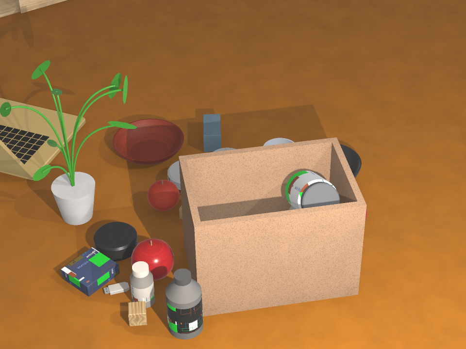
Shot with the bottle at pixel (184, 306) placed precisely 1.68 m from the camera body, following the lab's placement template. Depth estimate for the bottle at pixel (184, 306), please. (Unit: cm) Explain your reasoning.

Depth ≈ 168.0 cm (as stated)
So the depth is 168.0 cm.
